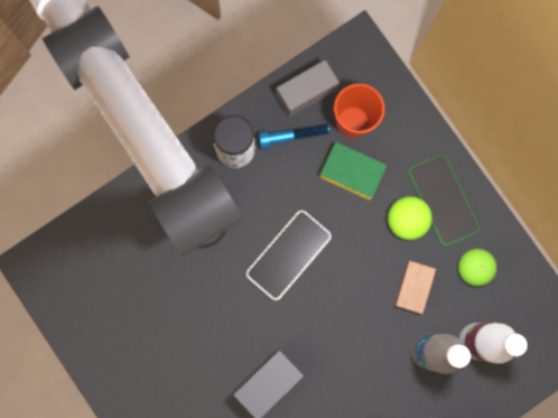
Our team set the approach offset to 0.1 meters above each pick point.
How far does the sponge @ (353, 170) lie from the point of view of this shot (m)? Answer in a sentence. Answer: The camera is separated from the sponge @ (353, 170) by 1.5 meters.
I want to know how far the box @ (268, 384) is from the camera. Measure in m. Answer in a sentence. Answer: The camera is separated from the box @ (268, 384) by 1.43 meters.
